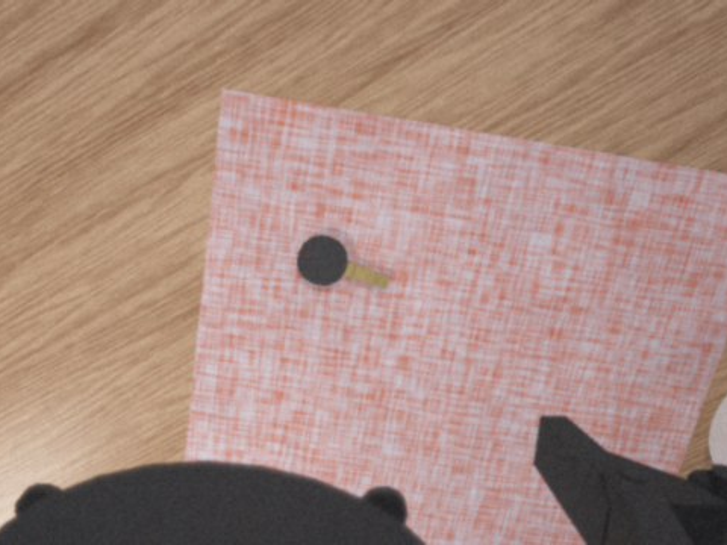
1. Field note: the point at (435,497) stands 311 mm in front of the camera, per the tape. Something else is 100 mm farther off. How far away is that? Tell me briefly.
That comes to 411 mm.
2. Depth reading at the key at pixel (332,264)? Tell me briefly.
That's 269 mm.
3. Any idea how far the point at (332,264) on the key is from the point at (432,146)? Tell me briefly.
77 mm
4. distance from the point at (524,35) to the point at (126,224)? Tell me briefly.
It comes to 216 mm.
